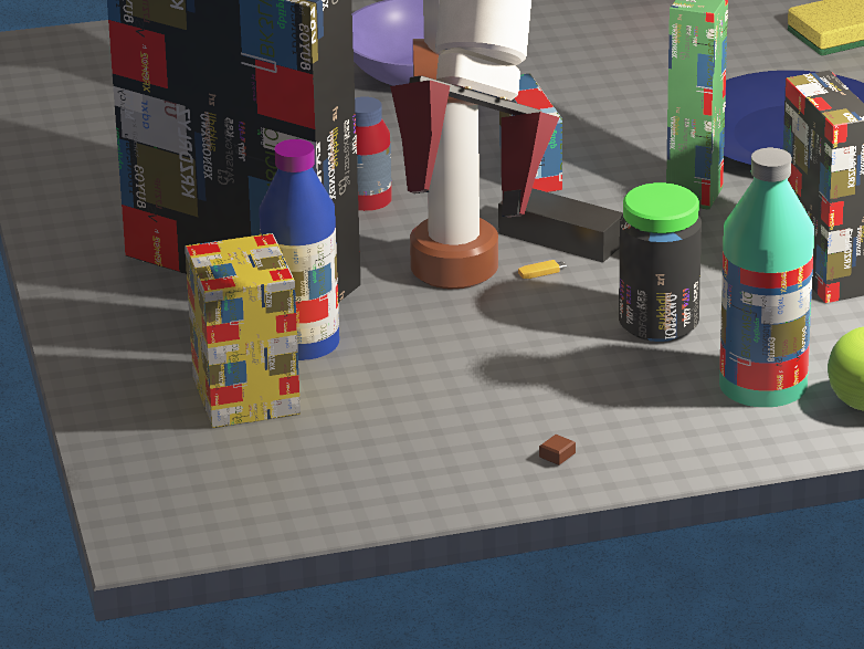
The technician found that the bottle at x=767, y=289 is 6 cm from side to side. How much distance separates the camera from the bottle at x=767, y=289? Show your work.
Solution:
Real size = 6.0 cm (your figure)
Edge pixels: (723, 276), (811, 279)
Size in the image = sqrt((811 - 723)**2 + (279 - 276)**2) = 88 px
Focal length ~ 3290 px
Distance = focal length * real size / size in the image = 3290 * 6.0 / 88 = 224.3 cm
